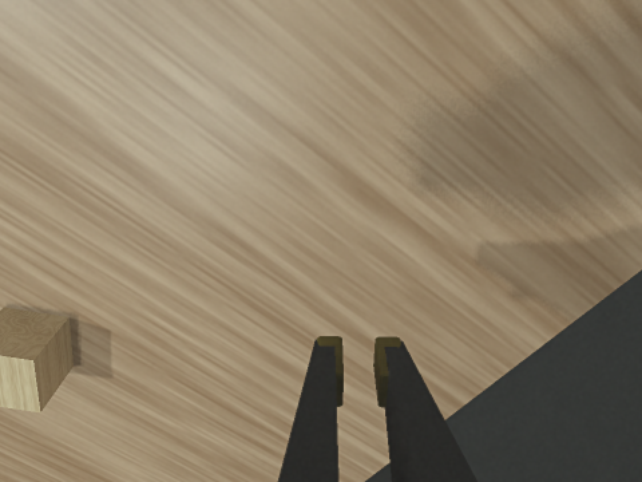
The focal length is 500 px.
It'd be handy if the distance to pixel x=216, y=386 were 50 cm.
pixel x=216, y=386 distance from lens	30.1 cm
